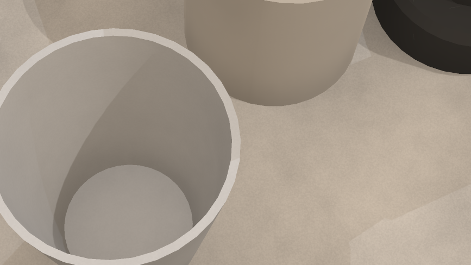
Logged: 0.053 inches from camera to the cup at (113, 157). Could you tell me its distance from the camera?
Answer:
That 0.053 inches doesn't fit this picture. I'd estimate 16.7 inches.
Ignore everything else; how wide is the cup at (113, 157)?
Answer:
3.5 inches
